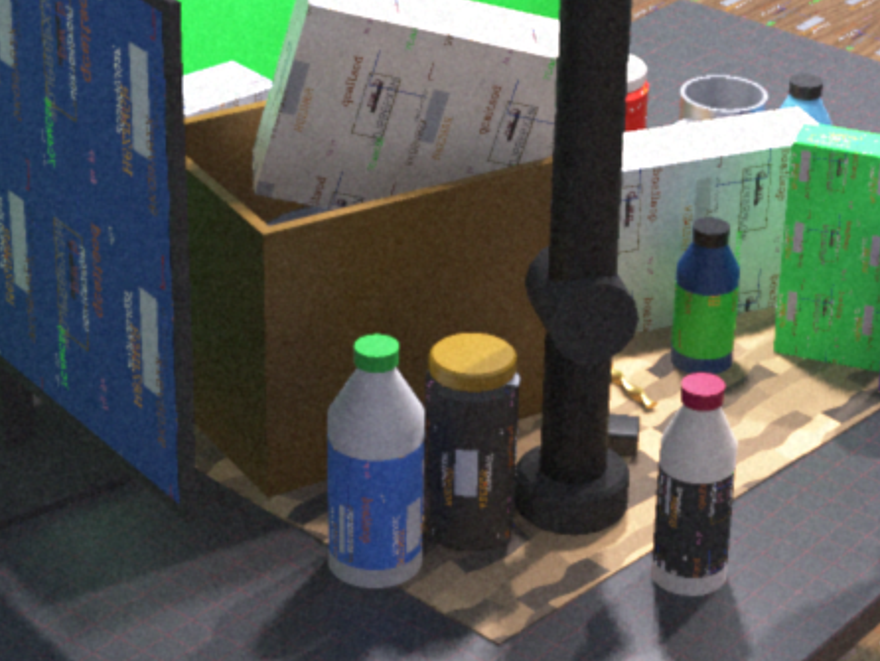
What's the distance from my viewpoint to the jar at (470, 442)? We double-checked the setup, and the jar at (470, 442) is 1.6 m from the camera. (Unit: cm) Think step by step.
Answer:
Distance = 160.0 cm (given)
There's nothing to calculate: the depth is 160.0 cm.
